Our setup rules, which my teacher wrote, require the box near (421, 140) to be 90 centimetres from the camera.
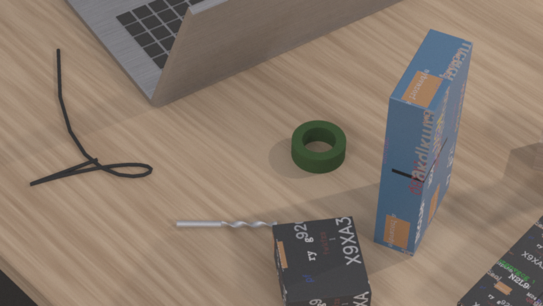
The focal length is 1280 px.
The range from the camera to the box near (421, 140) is 102 centimetres.
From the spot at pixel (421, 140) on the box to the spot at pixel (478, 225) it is 16 centimetres.
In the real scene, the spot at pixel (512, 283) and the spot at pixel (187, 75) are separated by 36 centimetres, point to point.
